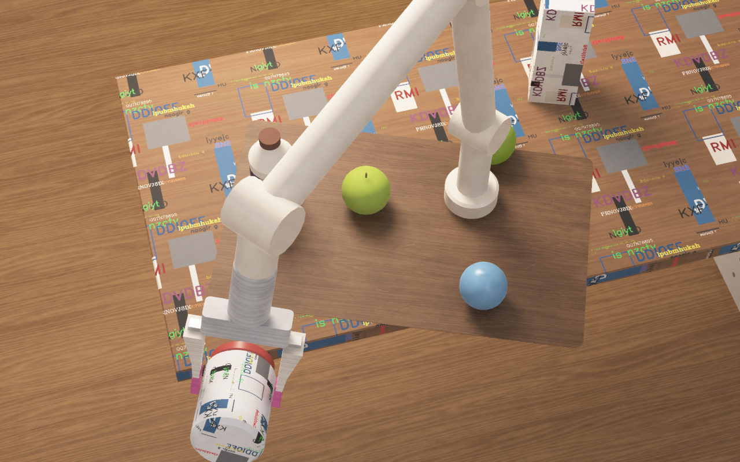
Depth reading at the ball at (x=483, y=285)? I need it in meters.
1.73 m
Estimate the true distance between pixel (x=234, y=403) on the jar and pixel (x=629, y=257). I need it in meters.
0.66 m
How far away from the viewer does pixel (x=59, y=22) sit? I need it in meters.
3.14 m
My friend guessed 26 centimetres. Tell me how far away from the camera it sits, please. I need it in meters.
3.14 m
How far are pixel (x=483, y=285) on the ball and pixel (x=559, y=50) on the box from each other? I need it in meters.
0.39 m
